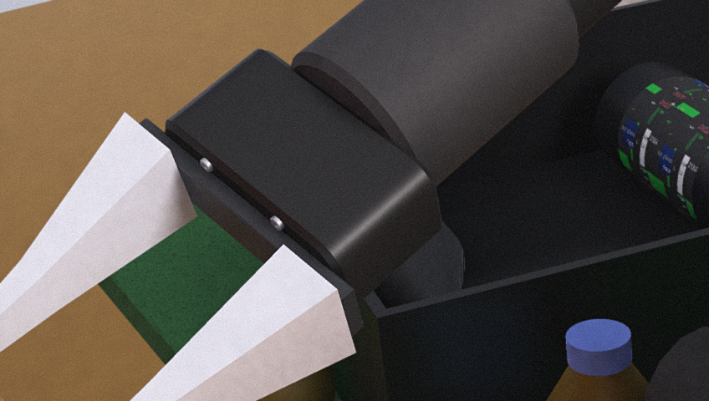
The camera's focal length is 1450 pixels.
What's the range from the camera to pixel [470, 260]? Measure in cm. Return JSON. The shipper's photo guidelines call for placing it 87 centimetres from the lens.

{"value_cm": 104.6}

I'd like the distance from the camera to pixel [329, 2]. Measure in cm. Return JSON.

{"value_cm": 472.9}

